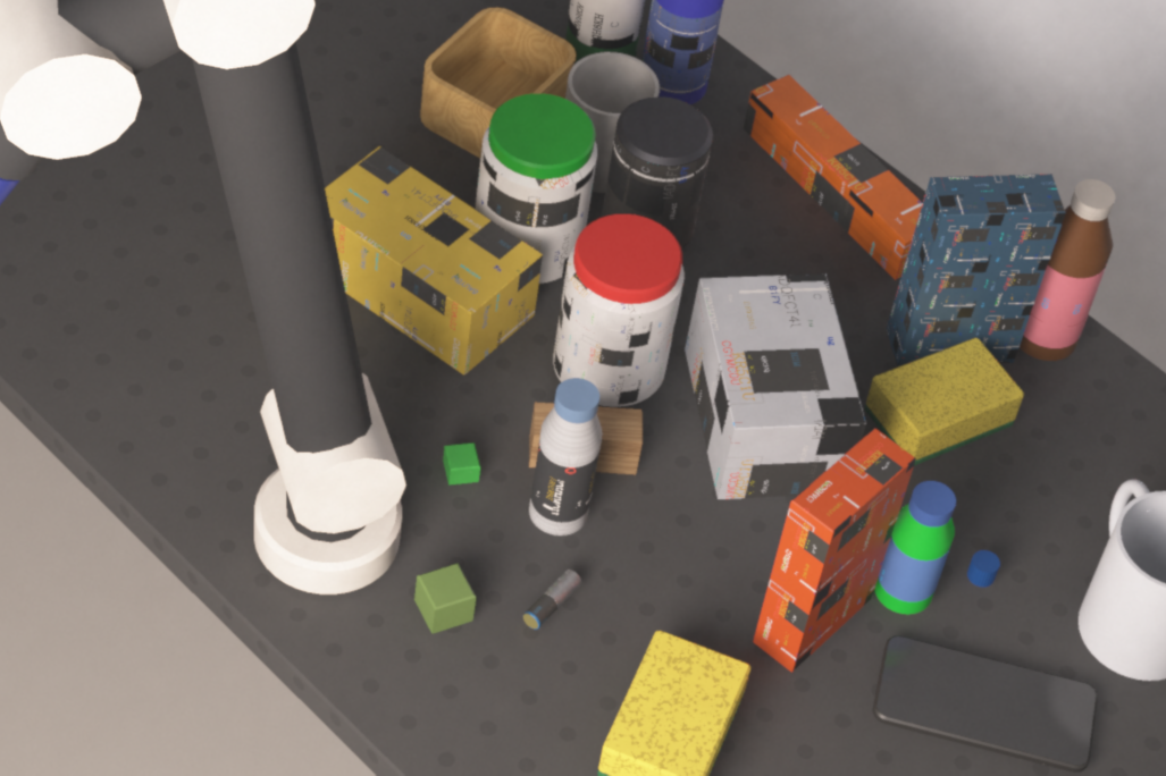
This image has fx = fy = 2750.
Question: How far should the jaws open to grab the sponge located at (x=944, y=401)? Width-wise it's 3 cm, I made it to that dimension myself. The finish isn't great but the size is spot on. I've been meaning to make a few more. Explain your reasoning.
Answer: Real size ~ 3.0 cm (given)
No estimate is needed, so the answer is 3.0 cm.
